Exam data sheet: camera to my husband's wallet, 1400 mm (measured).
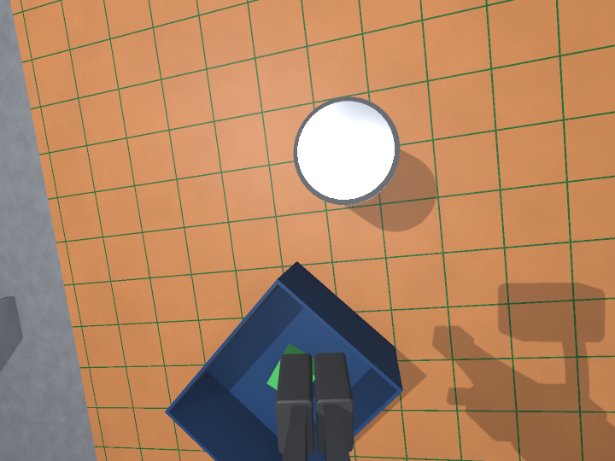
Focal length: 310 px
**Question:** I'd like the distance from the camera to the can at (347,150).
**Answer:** 212 mm.

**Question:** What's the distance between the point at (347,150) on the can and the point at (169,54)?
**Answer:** Around 264 mm, point to point.

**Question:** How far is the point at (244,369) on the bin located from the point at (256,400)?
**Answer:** About 40 mm.

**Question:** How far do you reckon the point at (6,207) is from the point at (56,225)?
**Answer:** 1371 mm

